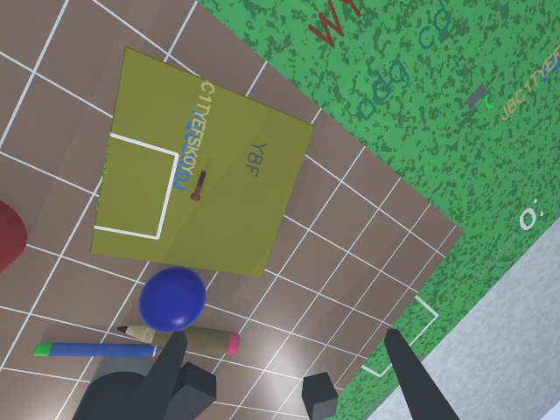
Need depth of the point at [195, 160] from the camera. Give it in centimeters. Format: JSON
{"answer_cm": 12.9}
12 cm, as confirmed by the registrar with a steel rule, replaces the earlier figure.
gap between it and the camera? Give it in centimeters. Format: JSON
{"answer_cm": 12}
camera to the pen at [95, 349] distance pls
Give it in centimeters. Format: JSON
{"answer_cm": 15.1}
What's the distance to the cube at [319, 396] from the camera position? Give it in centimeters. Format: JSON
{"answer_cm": 20.5}
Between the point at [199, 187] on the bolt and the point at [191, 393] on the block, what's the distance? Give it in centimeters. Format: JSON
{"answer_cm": 15}
